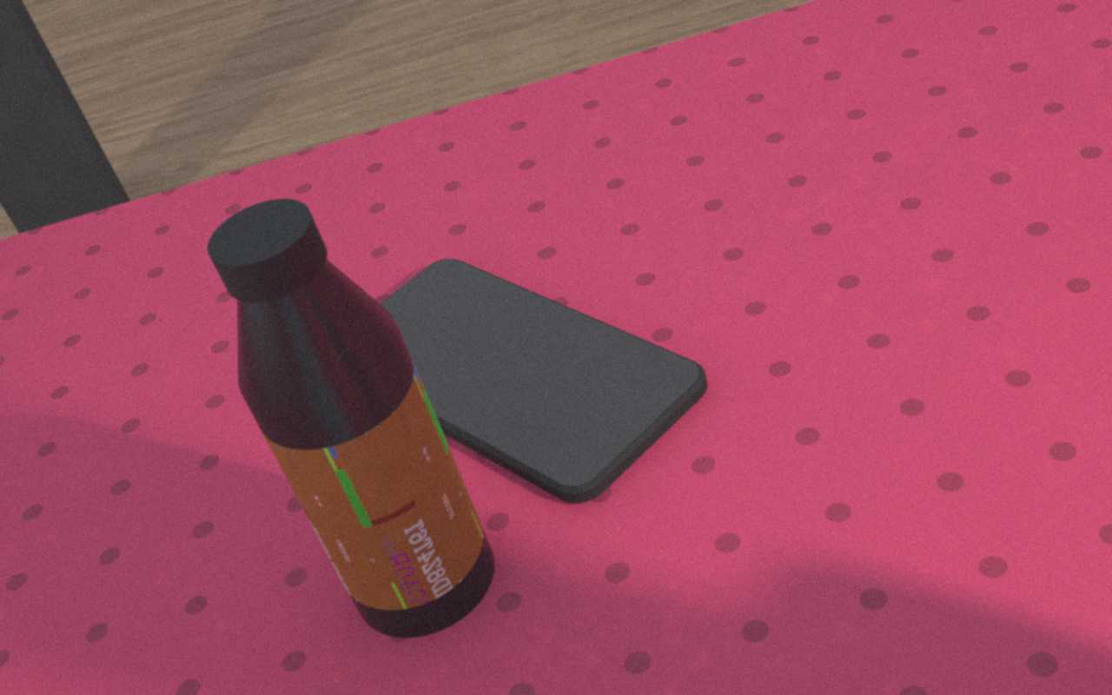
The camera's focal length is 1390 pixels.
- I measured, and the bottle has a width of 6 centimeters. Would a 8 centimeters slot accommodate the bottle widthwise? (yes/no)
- Yes
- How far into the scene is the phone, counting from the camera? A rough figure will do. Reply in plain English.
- The distance from the camera to the phone is 66 centimeters.
